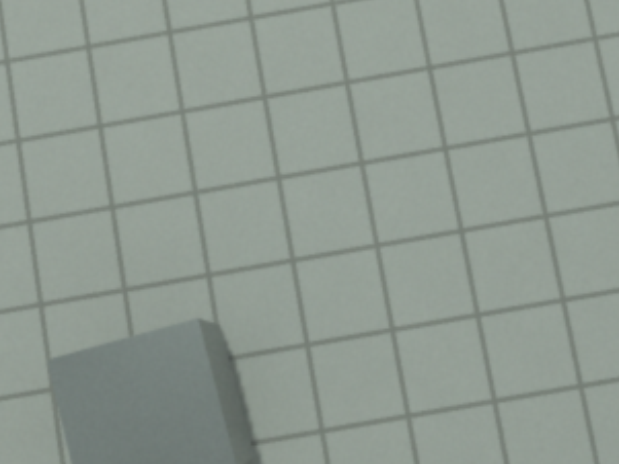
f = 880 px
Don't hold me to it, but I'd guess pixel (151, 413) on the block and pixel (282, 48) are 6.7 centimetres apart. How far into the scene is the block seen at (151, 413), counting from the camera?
Around 16.6 centimetres
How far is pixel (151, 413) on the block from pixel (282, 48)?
Around 9.1 centimetres
